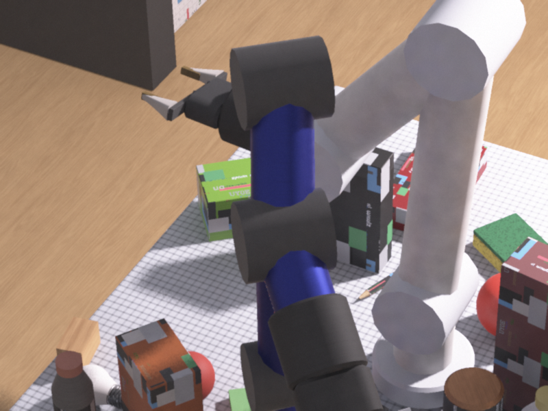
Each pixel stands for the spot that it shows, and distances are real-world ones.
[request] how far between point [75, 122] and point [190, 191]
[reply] 0.32 meters
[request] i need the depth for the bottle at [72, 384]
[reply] 2.07 meters
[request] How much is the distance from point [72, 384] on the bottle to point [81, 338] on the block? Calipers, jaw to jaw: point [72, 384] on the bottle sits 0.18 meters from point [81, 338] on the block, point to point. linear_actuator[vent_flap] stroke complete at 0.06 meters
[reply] 0.18 meters
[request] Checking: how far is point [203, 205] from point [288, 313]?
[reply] 0.81 meters
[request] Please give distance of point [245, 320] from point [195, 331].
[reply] 0.06 meters
